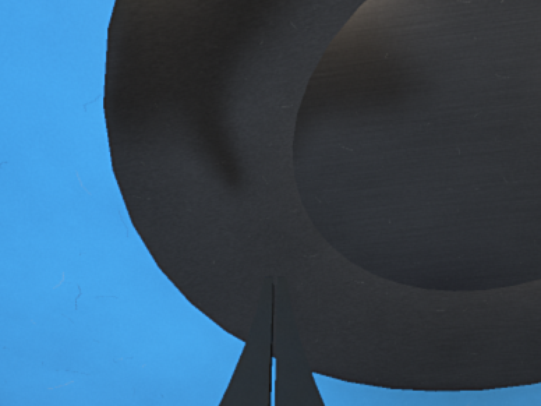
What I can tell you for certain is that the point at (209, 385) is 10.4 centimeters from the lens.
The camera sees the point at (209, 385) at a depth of 10.4 centimeters.
